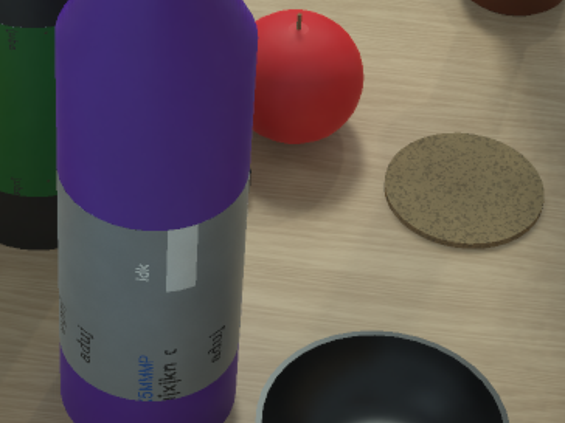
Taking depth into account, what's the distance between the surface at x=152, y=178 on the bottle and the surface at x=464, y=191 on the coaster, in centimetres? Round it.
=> ~31 cm
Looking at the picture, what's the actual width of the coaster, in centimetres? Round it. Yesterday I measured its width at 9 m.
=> Roughly 9 cm. The 9 m figure must have the wrong number or unit.
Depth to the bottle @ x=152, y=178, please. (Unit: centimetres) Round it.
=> ~99 cm
